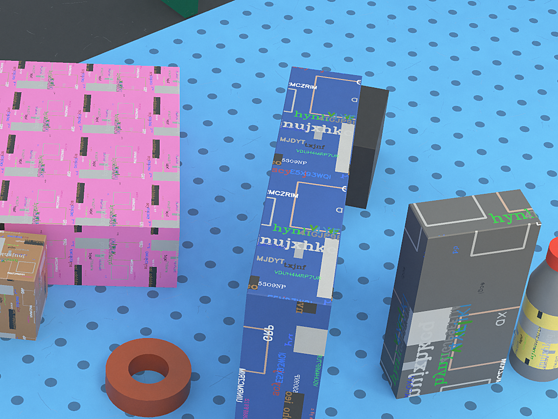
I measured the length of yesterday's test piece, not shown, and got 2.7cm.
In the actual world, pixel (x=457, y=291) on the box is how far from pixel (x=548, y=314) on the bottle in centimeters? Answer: roughly 9.1cm
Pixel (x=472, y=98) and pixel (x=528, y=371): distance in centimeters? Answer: roughly 38.6cm
